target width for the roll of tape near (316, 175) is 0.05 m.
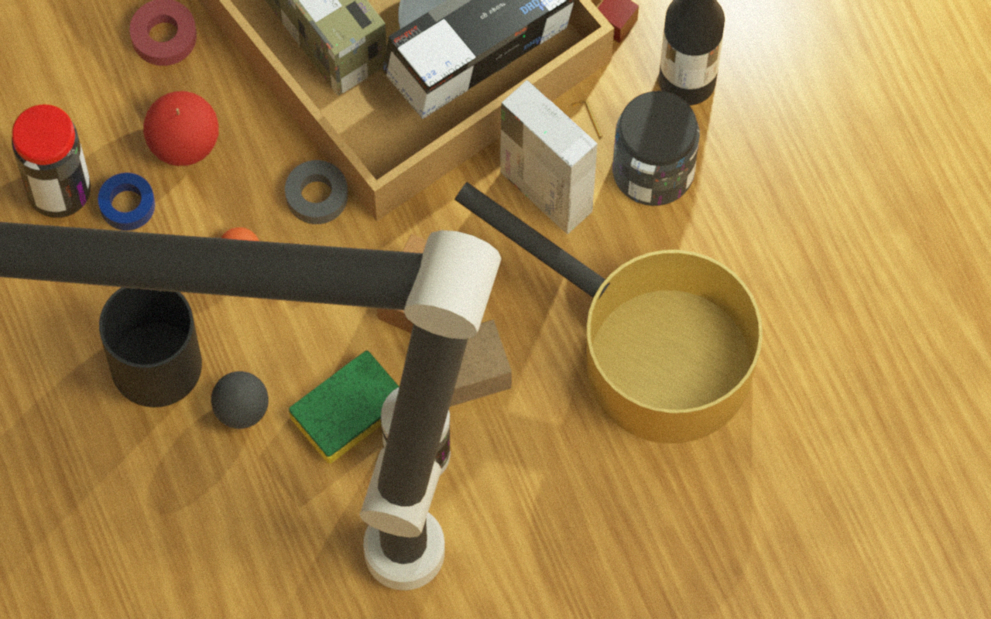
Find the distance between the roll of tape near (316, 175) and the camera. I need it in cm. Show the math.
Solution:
True span ≈ 6.2 cm
Opposite edges: (285, 192), (347, 192)
Apparent span = 347 - 285 = 62 px
Focal length ≈ 3440 px
Depth = focal length * true span / apparent span = 3440 * 6.2 / 62 = 344.0 cm
